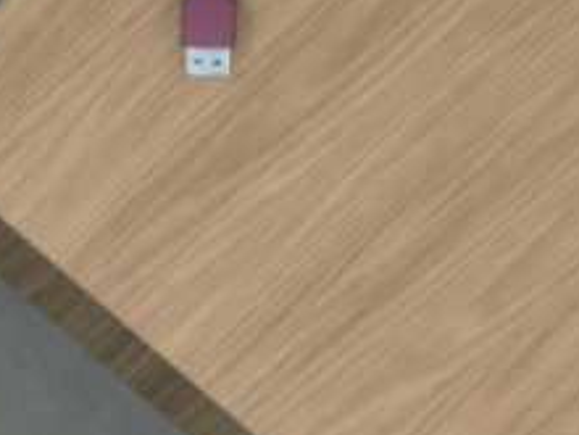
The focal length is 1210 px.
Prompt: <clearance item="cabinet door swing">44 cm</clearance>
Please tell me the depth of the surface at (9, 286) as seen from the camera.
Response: Around 115.6 cm.

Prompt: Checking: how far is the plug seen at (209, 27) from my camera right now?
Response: Around 39.8 cm.

